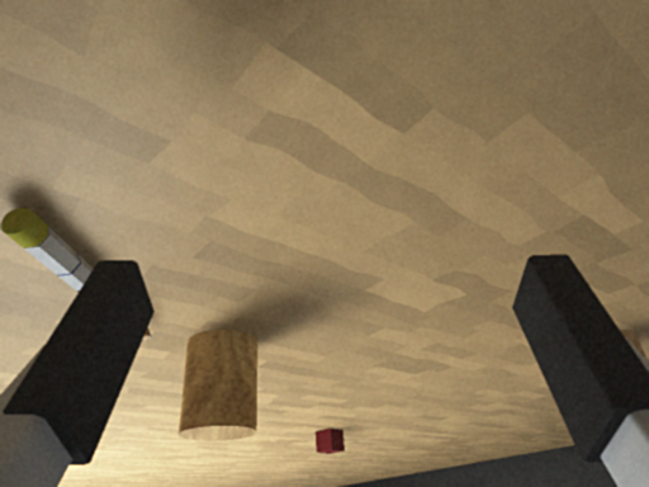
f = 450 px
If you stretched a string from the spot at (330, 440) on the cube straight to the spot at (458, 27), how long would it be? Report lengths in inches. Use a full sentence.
Going straight from the spot at (330, 440) on the cube to the spot at (458, 27) covers 16.6 inches.
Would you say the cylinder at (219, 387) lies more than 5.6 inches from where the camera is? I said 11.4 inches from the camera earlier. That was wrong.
Yep.
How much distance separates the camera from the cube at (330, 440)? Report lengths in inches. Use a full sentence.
The cube at (330, 440) is at a depth of 17.4 inches.
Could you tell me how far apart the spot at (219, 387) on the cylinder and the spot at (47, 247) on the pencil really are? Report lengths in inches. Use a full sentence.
The straight-line distance between the spot at (219, 387) on the cylinder and the spot at (47, 247) on the pencil is 3.9 inches.
